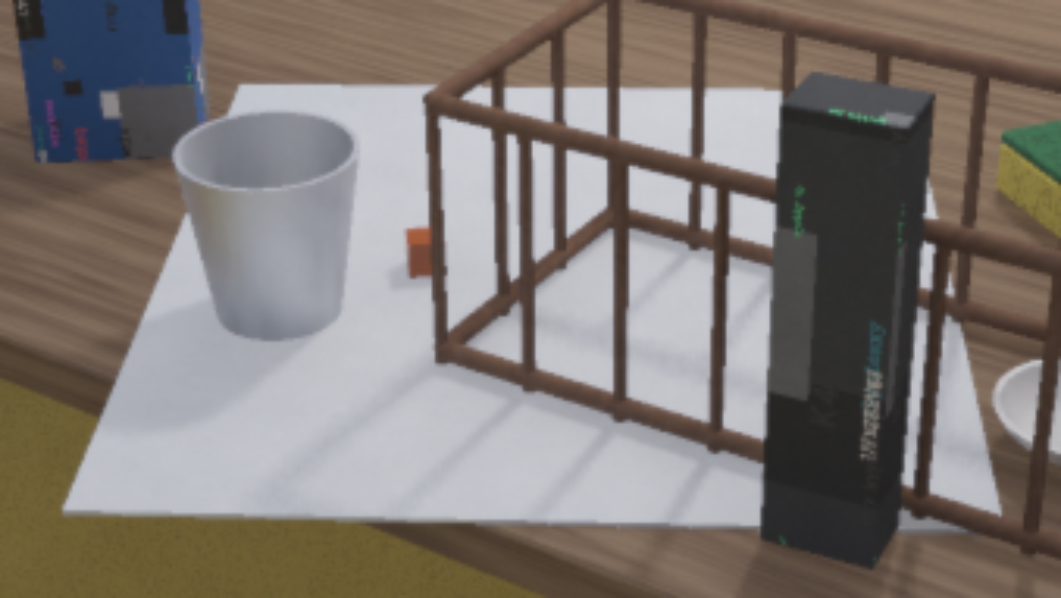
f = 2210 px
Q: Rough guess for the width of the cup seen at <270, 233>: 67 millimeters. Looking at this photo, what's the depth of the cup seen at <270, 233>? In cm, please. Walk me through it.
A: Physical size ≈ 7.4 cm
Endpoints: (192, 225), (348, 225)
Apparent size = 348 − 192 = 156 px
Depth = focal length × physical size / apparent size = 2210 × 7.4 / 156 = 104.8 cm
